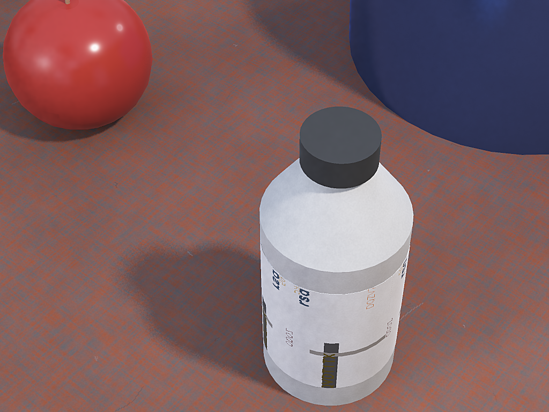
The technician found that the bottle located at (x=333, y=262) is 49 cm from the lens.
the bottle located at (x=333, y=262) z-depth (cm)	49
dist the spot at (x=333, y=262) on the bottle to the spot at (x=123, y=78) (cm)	26.5
